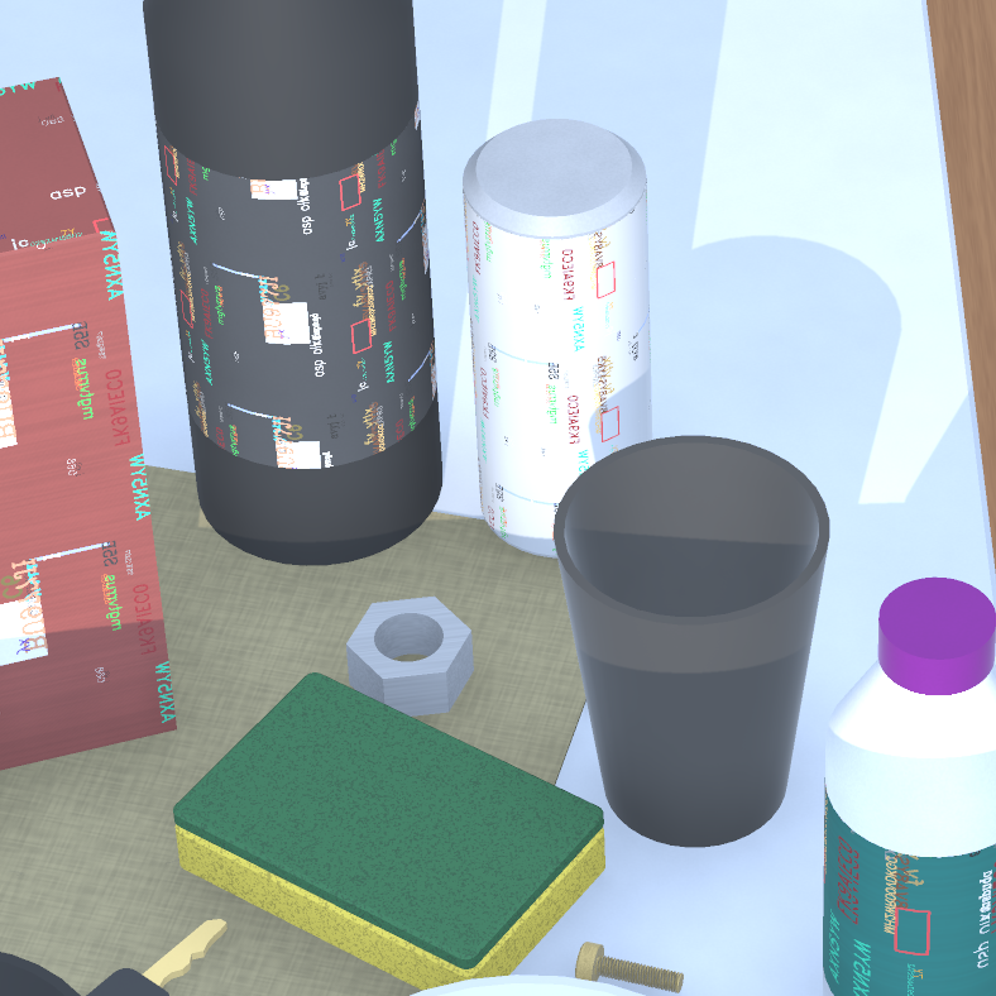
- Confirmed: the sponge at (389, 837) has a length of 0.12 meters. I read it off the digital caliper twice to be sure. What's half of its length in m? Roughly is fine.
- 0.06 meters
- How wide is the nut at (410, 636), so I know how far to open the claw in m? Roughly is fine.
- 0.04 meters
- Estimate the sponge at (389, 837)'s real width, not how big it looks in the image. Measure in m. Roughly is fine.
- 0.08 meters
